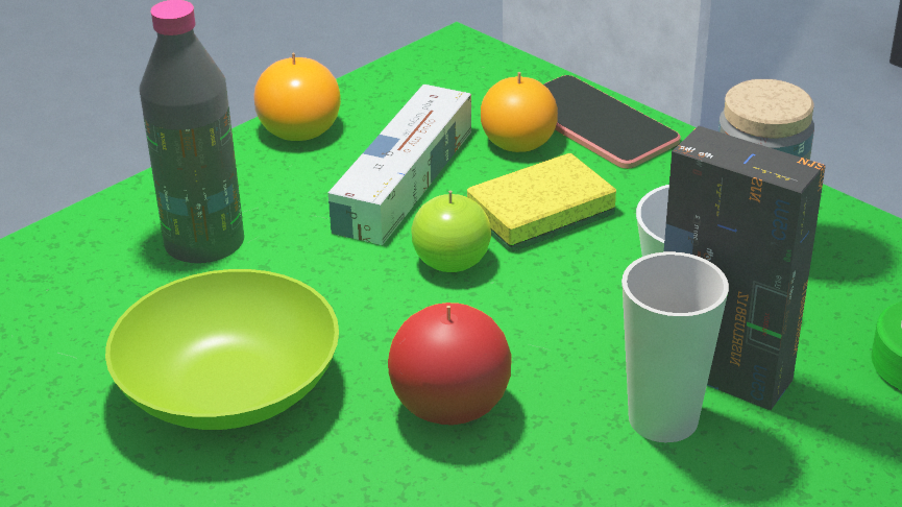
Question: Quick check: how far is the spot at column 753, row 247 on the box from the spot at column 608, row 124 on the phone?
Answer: 0.373 m.

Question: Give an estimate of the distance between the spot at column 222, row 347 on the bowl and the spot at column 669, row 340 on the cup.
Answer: 0.331 m.

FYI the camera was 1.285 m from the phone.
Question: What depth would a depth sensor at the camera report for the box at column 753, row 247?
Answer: 0.931 m.

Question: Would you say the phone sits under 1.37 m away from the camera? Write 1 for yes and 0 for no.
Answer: 1

